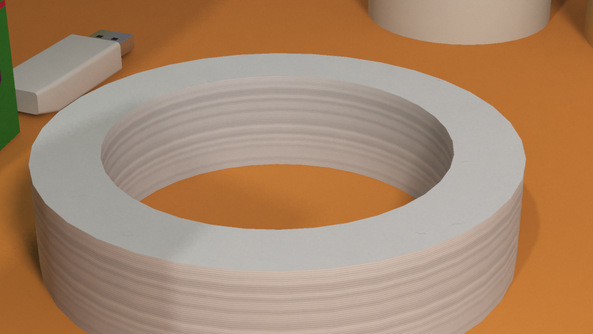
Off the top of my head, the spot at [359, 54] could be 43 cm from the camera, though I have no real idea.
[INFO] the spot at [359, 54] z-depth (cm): 37.9
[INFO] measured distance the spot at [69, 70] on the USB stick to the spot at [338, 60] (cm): 8.1
